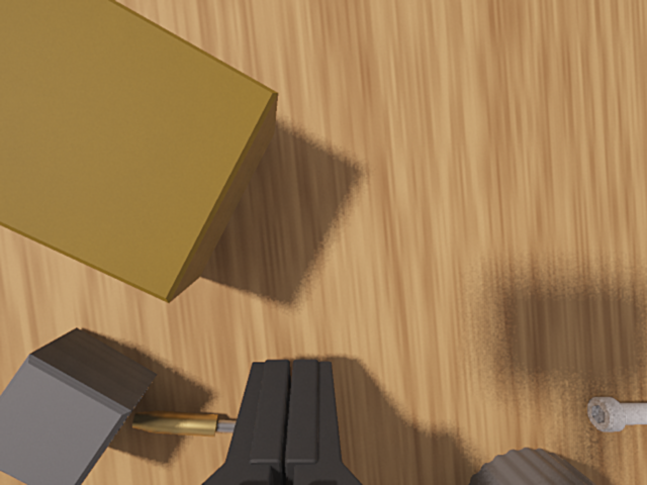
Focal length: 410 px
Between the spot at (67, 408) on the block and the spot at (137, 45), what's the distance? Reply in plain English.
That's roughly 9.3 cm.
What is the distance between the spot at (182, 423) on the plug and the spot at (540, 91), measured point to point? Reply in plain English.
Close to 17.5 cm.
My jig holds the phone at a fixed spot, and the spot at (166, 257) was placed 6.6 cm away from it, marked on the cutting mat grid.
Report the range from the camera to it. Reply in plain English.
Depth: 6.6 cm.
